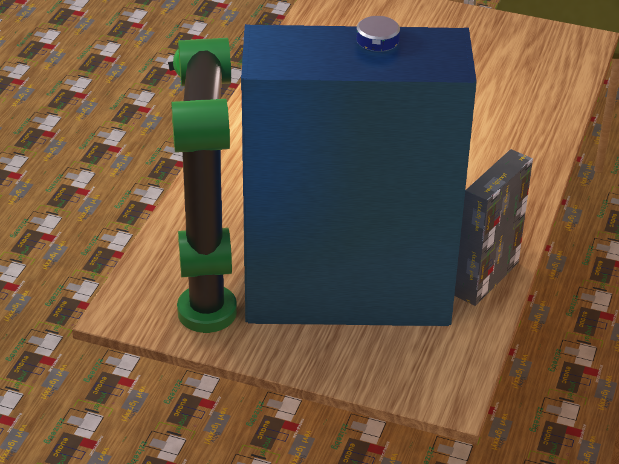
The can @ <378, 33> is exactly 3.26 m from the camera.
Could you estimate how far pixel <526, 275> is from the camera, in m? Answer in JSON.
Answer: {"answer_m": 3.79}
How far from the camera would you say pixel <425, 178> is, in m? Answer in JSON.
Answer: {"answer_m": 3.36}
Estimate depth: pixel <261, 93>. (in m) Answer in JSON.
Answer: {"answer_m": 3.21}
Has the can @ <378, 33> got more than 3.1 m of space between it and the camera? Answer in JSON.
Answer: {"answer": true}
